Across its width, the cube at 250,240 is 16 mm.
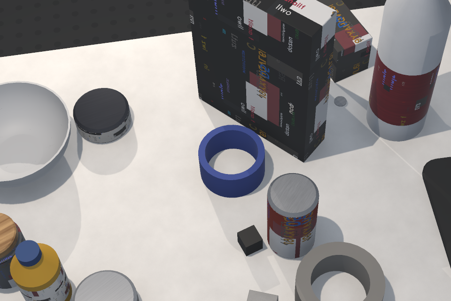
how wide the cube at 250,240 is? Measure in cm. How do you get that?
Physical size = 1.6 cm (from the question)
There's nothing to calculate: the width is 1.6 cm.
